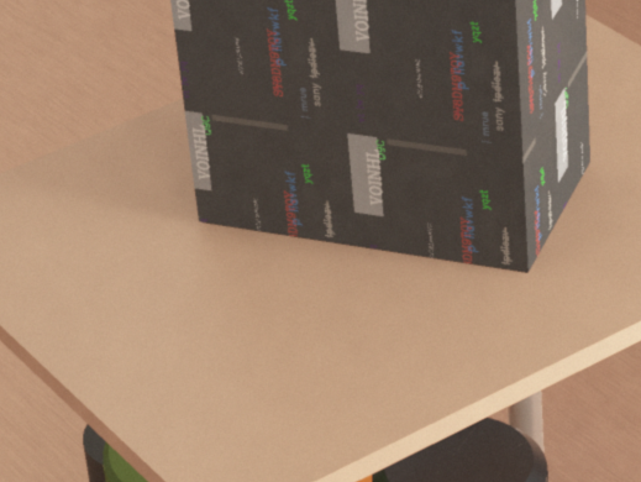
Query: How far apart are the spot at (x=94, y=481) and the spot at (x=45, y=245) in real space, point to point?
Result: 276 mm.
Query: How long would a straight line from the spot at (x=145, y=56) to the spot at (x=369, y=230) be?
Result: 587 mm.
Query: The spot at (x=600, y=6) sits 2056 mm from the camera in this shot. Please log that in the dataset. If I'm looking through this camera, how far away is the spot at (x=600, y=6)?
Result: 2056 mm.
